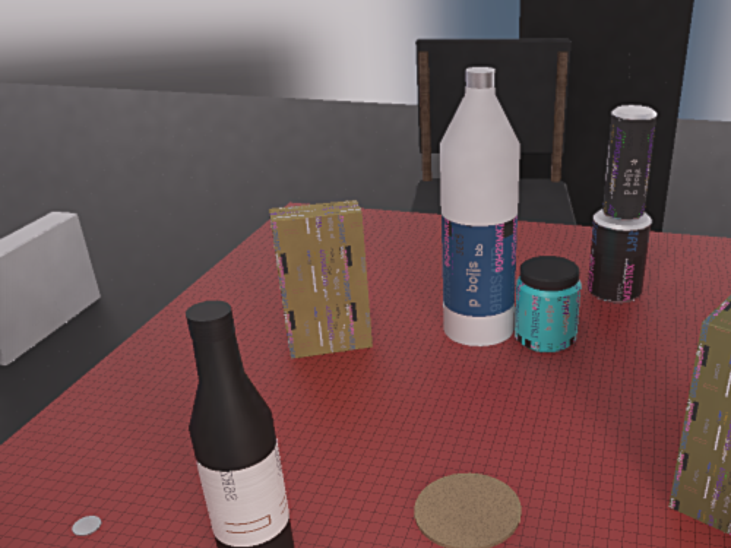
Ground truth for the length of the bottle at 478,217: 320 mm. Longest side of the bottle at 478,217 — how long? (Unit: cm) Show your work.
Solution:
Actual size ≈ 32.0 cm (from the question)
No estimate is needed, so the answer is 32.0 cm.
